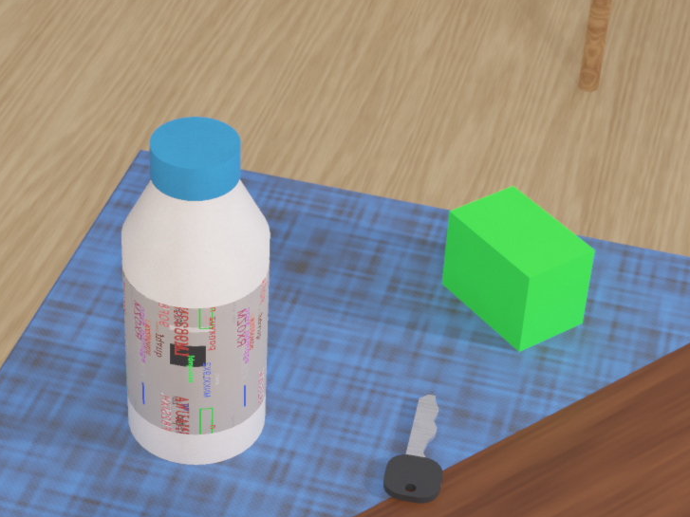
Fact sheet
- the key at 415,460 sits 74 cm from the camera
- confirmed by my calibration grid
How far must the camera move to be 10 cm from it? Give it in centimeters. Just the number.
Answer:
64
